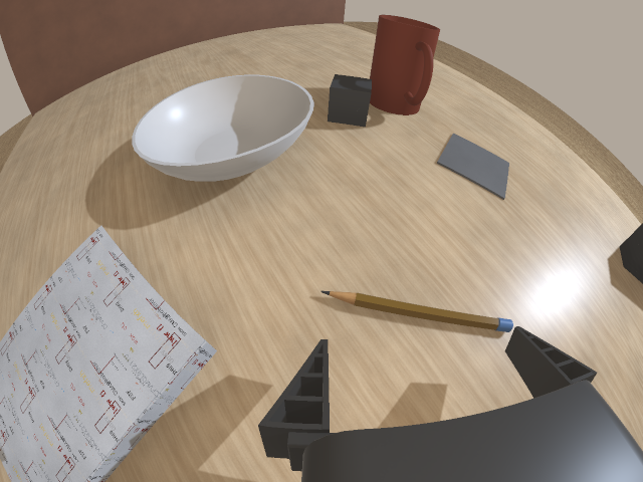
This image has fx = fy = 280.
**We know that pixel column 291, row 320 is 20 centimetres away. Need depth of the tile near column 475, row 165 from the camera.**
32.7 centimetres from the camera.

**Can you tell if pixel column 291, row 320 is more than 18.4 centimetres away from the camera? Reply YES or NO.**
YES

